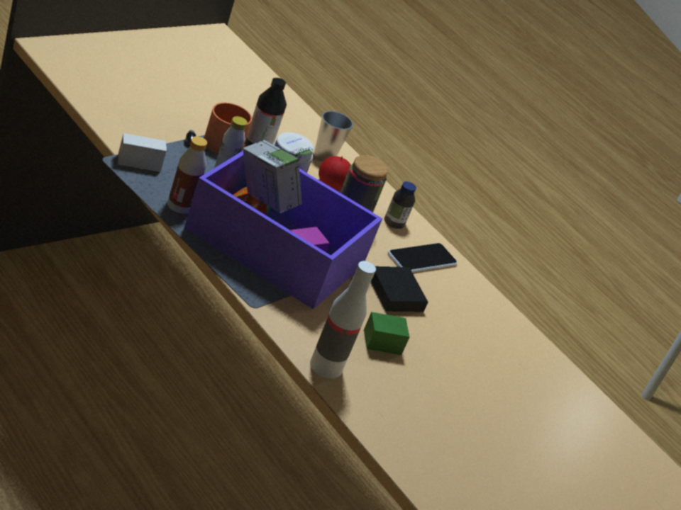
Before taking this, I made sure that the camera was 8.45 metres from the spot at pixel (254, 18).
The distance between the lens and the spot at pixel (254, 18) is 8.45 metres.
